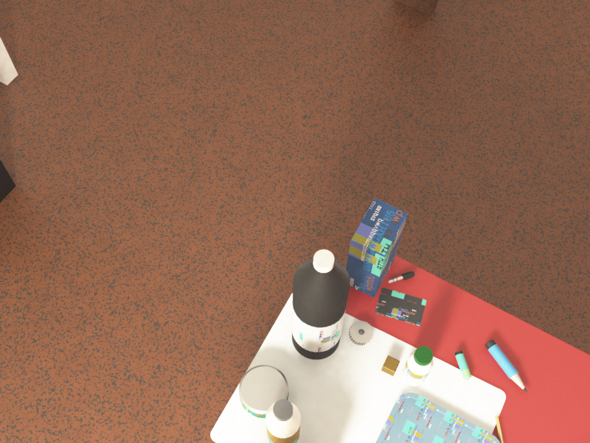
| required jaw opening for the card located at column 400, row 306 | 2 inches |
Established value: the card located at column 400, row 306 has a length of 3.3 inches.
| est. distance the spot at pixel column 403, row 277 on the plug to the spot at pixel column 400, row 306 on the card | 2.2 inches |
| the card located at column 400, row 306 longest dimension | 3.3 inches |
